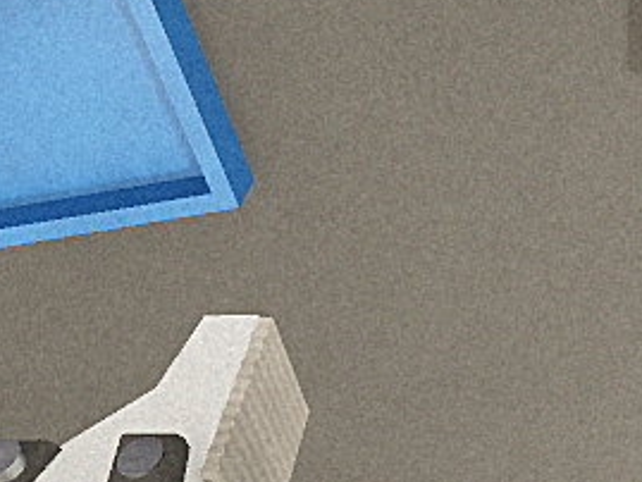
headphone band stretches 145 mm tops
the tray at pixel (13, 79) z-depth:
326 mm
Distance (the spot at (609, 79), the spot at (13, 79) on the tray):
211 mm
